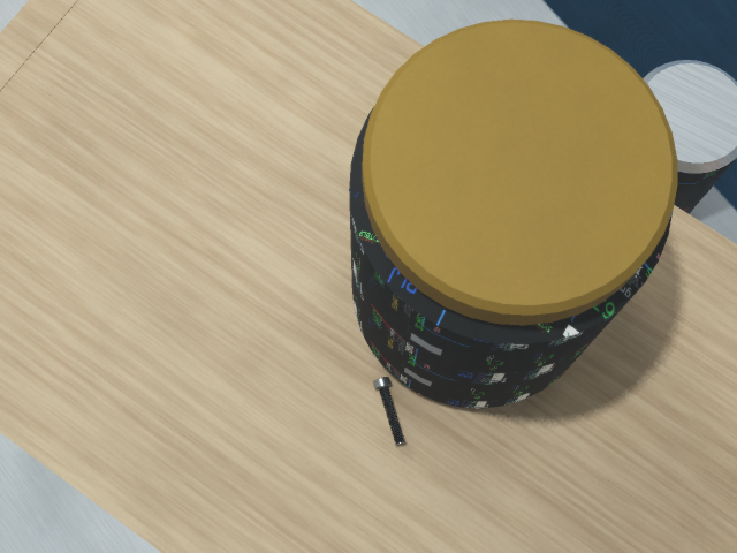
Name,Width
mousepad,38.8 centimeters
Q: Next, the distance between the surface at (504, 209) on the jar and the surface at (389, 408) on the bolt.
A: around 13.3 centimeters
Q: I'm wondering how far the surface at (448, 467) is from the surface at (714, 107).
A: around 31 centimeters
